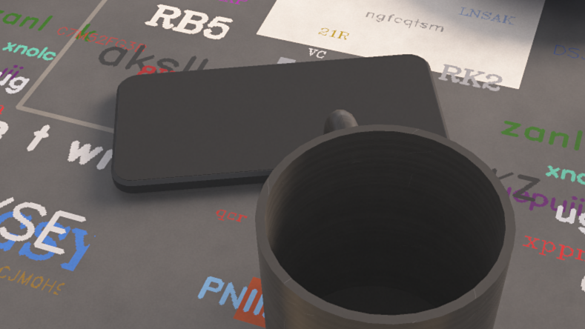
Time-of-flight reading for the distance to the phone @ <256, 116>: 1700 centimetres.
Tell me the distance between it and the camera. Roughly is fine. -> Roughly 43 centimetres. The 1700 centimetres figure must have the wrong number or unit.
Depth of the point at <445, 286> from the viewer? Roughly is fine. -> 34 centimetres.
